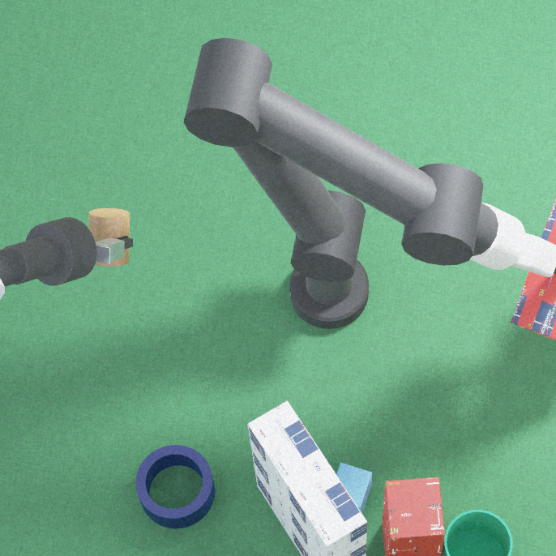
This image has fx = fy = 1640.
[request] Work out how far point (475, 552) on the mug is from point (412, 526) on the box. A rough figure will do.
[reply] 0.2 m.
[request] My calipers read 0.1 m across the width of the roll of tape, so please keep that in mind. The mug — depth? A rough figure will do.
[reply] 2.2 m.
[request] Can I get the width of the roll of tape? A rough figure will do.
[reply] 0.1 m.
